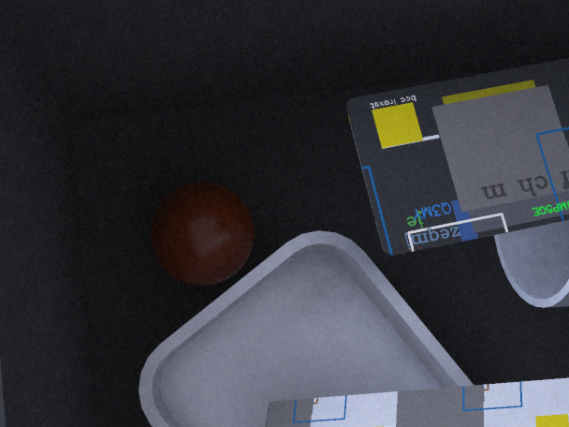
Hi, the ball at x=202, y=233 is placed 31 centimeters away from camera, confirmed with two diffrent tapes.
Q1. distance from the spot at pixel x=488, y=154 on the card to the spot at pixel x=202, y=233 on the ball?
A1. Taking depth into account, the spot at pixel x=488, y=154 on the card and the spot at pixel x=202, y=233 on the ball are 9.4 centimeters apart.

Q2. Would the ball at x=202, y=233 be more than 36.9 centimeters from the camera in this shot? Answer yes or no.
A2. no

